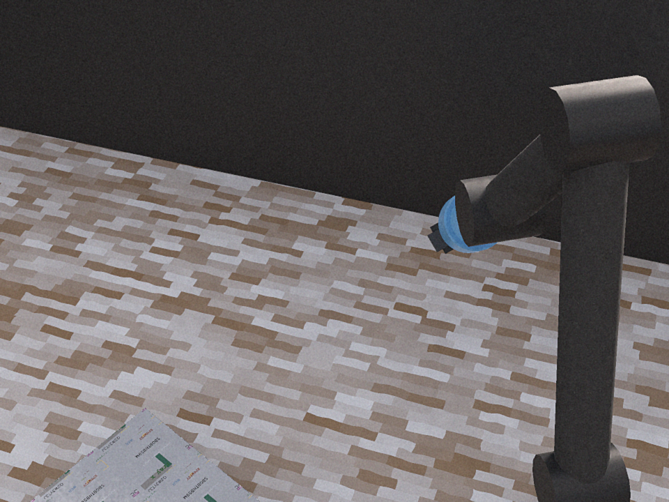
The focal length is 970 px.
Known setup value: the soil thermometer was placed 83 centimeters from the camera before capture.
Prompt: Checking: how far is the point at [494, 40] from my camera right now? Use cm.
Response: 106 centimeters

